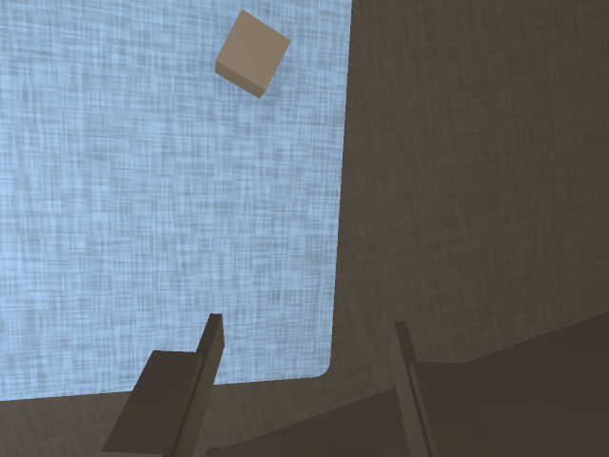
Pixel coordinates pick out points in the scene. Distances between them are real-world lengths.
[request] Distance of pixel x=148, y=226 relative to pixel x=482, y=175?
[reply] around 307 millimetres
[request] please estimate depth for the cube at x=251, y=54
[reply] around 284 millimetres
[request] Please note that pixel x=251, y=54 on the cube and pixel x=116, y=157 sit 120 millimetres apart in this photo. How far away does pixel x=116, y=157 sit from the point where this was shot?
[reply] around 287 millimetres
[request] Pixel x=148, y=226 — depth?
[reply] around 299 millimetres
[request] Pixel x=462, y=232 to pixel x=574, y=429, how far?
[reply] around 335 millimetres
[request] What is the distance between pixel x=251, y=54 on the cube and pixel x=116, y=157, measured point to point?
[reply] 120 millimetres
